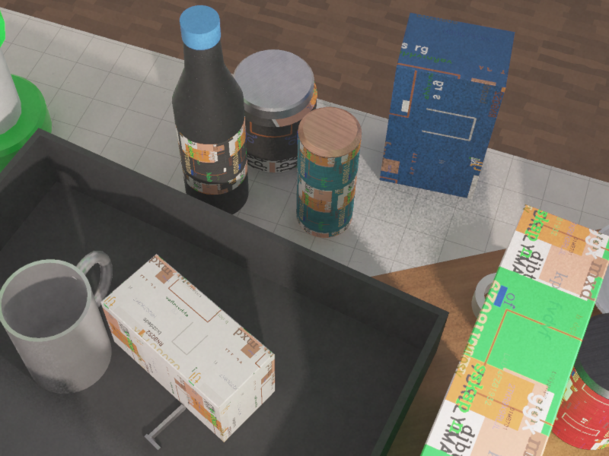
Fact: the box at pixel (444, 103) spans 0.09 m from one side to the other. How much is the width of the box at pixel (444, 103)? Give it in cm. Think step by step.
Real span ~ 9.0 cm, as given
There's nothing to calculate: the width is 9.0 cm.
